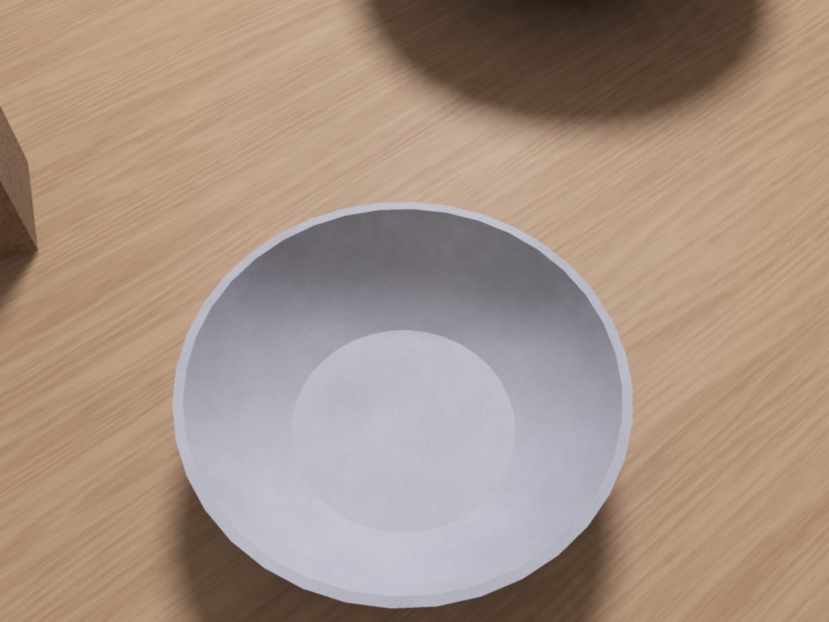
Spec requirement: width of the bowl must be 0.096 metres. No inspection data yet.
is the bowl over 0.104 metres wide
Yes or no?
Yes

